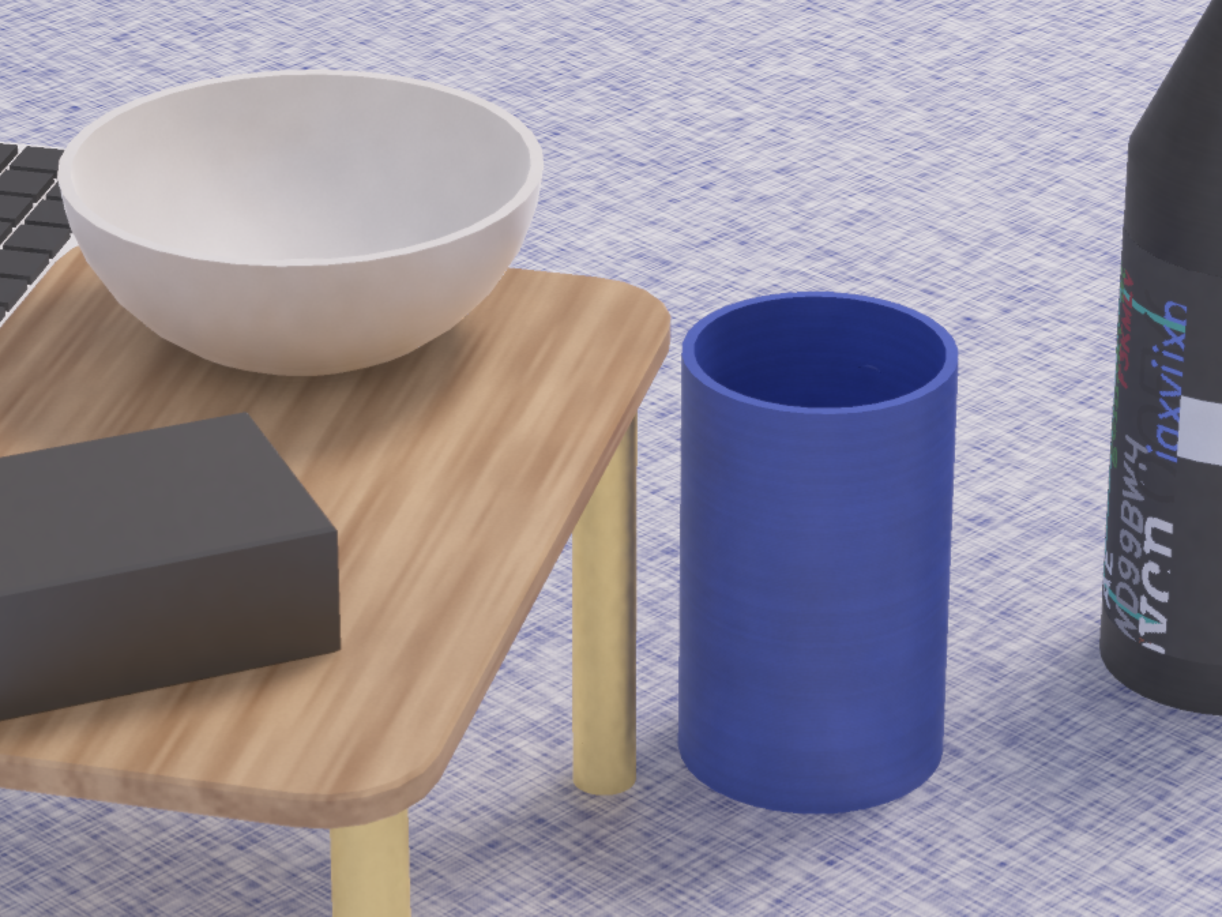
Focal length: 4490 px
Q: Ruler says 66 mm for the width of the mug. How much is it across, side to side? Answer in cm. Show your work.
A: Physical span ≈ 6.6 cm (from the question)
So the width is 6.6 cm.
